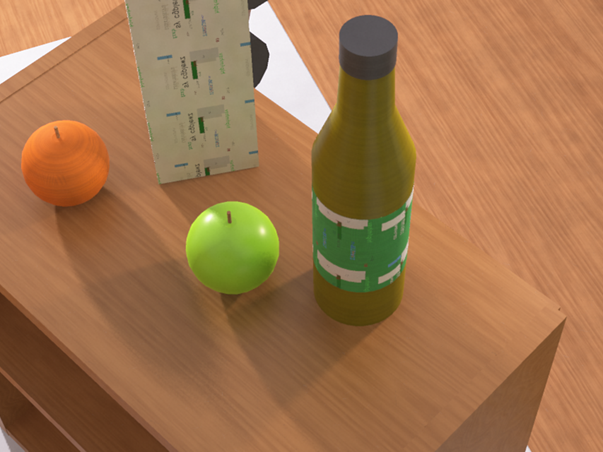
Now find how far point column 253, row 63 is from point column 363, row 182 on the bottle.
approximately 660 mm
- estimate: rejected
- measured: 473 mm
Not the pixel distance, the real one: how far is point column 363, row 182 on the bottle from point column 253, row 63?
473 mm
